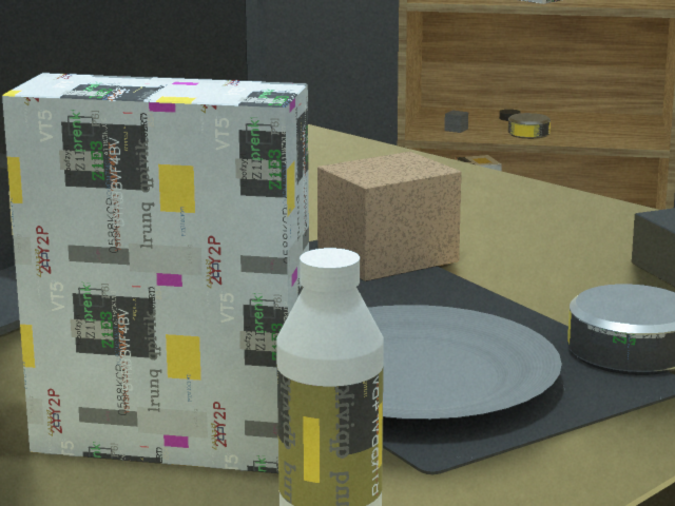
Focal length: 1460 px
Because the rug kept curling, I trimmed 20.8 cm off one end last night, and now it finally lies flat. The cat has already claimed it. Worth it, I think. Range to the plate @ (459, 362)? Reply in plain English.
It's roughly 95.9 cm from the lens.
